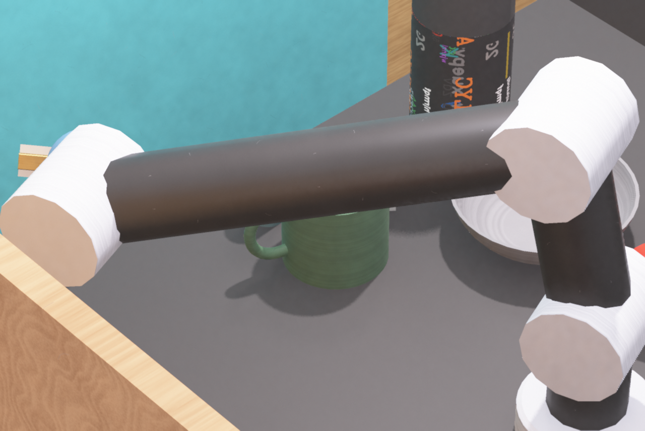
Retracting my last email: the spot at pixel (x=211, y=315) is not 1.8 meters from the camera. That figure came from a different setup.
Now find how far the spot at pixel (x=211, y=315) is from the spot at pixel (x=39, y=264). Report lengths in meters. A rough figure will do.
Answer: 0.3 meters
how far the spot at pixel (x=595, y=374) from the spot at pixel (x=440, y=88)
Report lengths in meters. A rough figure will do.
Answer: 0.4 meters
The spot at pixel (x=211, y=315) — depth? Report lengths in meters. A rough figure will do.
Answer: 2.2 meters
